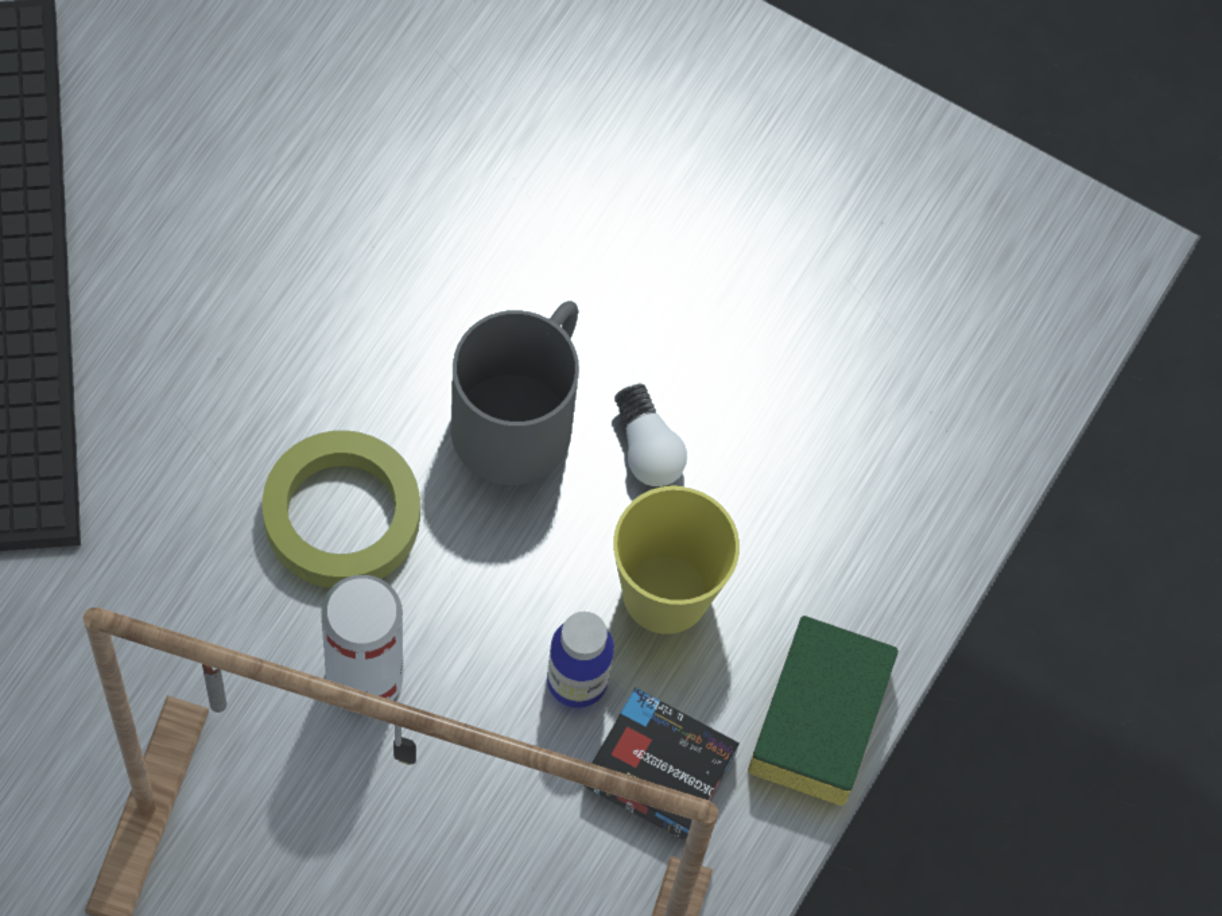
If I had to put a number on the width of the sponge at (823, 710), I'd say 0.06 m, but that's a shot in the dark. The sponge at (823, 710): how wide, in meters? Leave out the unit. 0.07
